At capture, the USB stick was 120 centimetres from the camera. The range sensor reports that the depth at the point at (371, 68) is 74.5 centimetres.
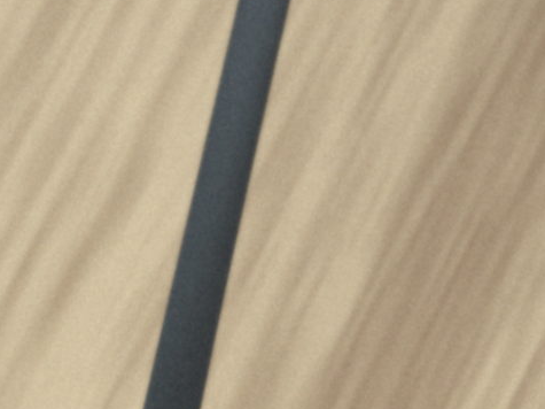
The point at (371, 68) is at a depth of 74.5 centimetres.
